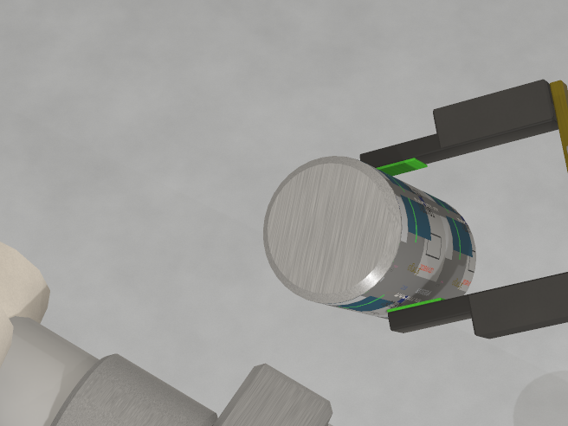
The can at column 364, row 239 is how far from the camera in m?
0.661 meters

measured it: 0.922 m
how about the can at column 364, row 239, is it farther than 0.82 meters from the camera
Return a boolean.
True

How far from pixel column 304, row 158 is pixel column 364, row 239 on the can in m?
0.647 meters

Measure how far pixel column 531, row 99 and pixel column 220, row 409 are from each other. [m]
0.528 meters

